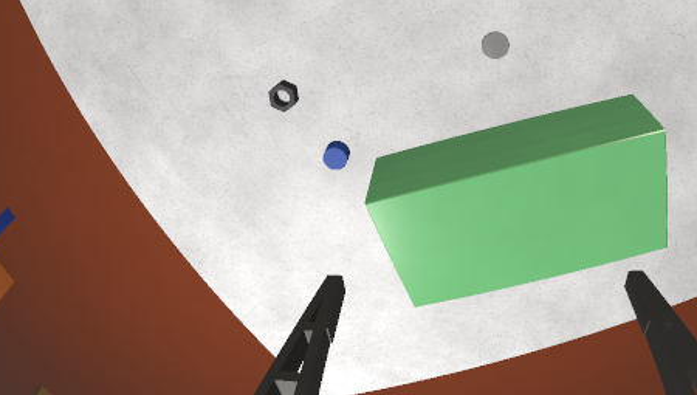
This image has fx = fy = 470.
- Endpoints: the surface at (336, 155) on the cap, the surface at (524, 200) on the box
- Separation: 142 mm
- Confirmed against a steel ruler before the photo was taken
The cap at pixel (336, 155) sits 353 mm from the camera.
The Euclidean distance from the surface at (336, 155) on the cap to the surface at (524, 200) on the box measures 142 mm.
